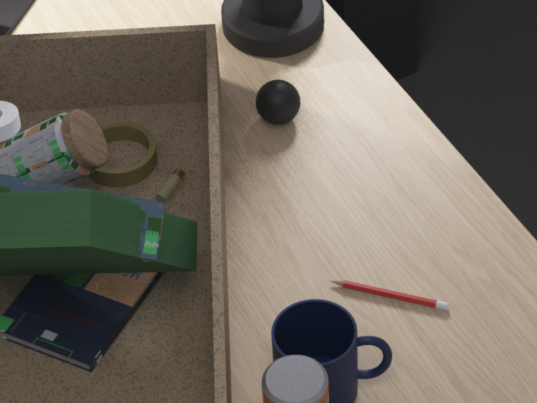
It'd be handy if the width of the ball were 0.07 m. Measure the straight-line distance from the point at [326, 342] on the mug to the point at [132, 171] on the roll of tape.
0.36 m
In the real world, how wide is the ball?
0.06 m
